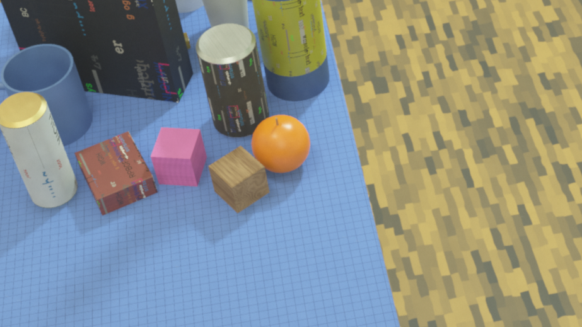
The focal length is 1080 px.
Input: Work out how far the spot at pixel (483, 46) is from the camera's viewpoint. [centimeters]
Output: Its depth is about 253.4 centimeters.
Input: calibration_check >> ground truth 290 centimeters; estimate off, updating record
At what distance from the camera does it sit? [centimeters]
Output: From what you told me, 290 centimeters.
